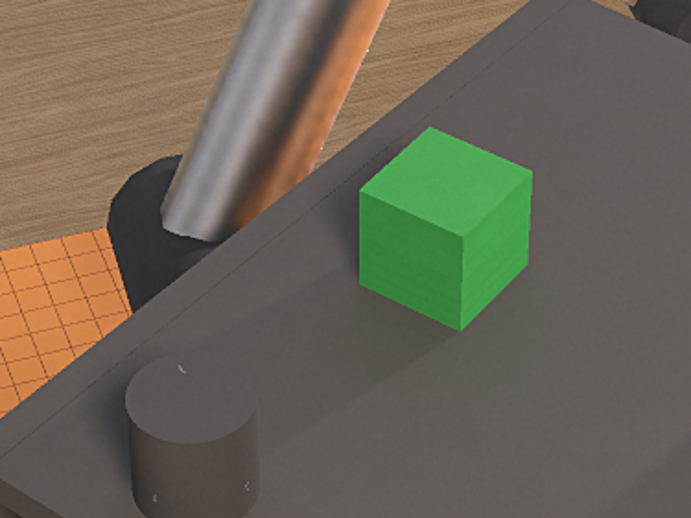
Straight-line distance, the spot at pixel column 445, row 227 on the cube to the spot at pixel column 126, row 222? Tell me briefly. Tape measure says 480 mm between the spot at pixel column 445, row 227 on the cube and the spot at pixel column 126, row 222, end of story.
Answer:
Using the given value, 480 mm.
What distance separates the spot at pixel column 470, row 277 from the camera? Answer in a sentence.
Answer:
That's 717 mm.
